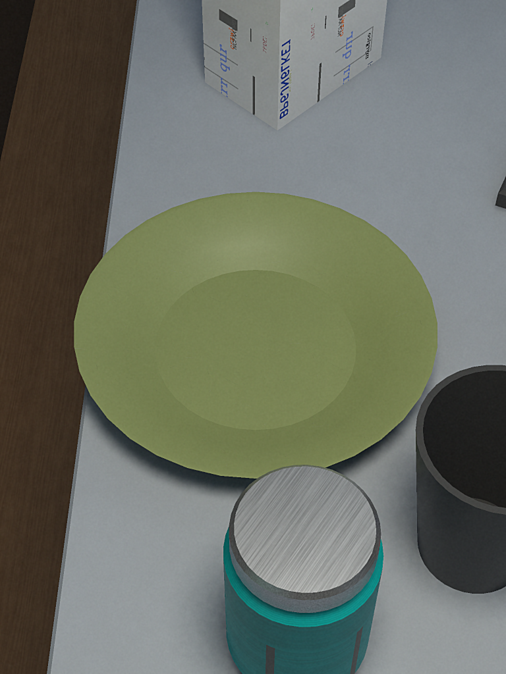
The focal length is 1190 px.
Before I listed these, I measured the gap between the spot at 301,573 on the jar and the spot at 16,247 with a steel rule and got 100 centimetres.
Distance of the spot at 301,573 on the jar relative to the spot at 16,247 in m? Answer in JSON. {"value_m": 1}
